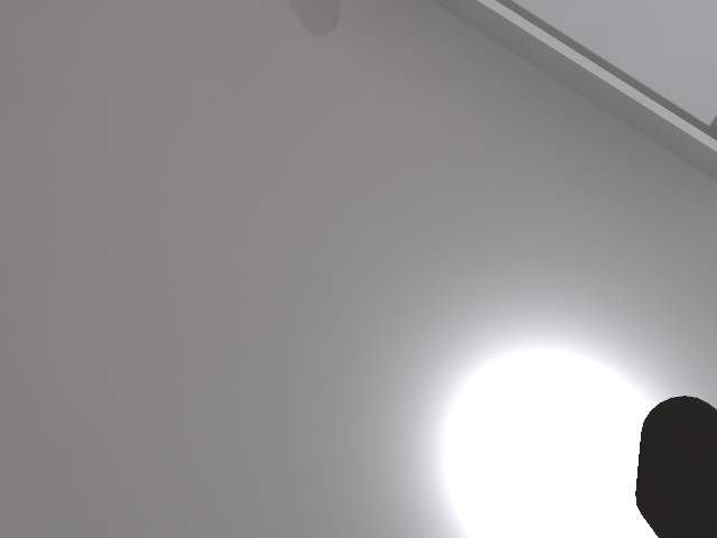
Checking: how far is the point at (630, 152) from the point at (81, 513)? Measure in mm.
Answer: 260
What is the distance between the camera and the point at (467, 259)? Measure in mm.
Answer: 242
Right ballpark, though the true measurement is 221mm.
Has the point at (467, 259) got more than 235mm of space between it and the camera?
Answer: no
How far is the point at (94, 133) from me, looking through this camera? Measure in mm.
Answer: 216
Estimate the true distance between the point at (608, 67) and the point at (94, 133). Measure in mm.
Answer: 174
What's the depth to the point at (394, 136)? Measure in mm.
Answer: 215
